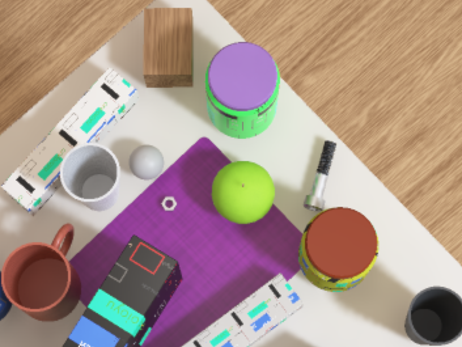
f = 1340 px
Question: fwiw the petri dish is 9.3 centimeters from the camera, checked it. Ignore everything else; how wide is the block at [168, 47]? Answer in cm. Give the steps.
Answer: Depth ≈ 161.8 cm
Endpoints: (144, 47), (193, 47)
Size in pixels = 193 - 144 = 49 px
True size = depth × size in pixels / focal length = 161.8 × 49 / 1340 = 5.9 cm
